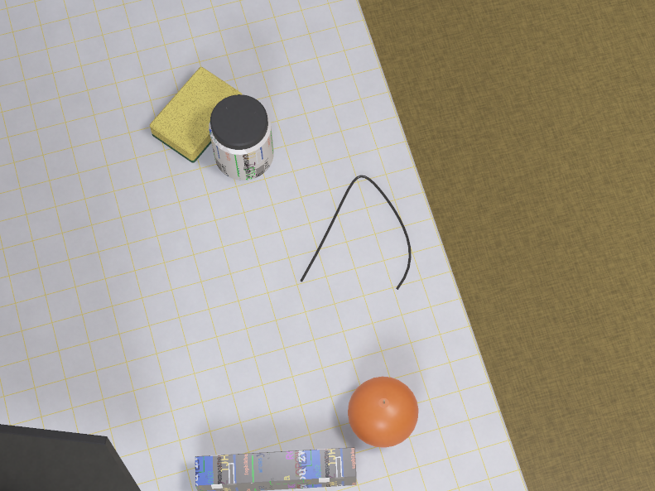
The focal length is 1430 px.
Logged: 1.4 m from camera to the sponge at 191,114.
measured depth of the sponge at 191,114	1.4 m
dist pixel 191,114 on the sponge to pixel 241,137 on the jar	0.1 m
